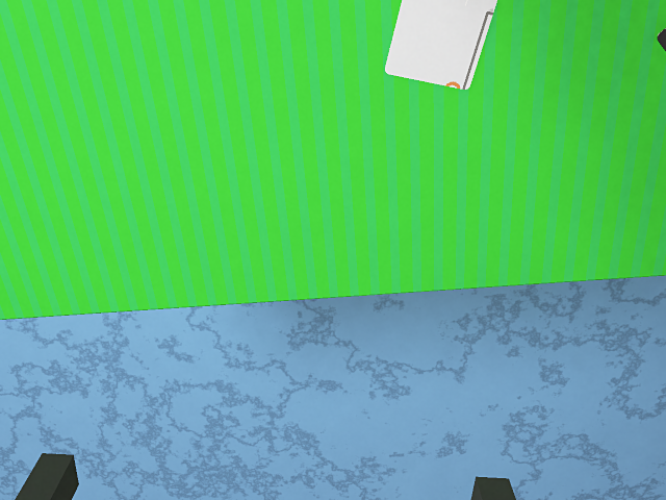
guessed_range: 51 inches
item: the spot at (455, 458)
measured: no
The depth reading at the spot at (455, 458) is 60.3 inches.
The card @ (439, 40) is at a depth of 14.2 inches.
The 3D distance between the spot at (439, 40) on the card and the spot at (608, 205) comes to 6.4 inches.
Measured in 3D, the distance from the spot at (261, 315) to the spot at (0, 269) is 36 inches.
